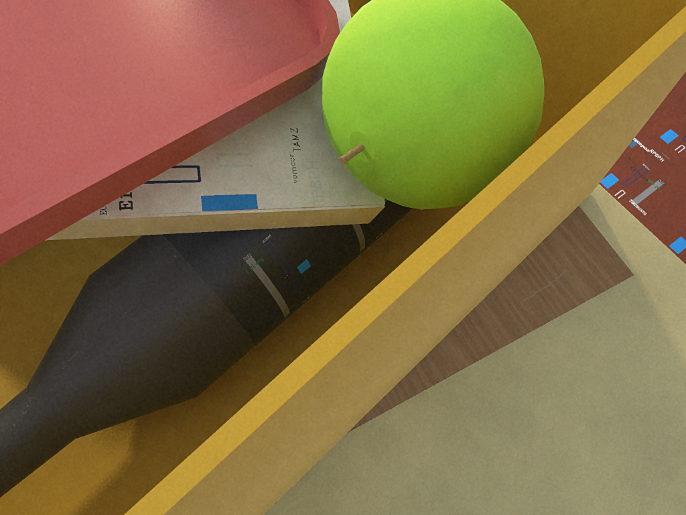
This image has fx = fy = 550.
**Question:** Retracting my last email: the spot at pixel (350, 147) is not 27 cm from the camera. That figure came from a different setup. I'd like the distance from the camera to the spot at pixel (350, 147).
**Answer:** 19.9 cm

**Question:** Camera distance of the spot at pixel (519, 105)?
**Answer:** 18 cm

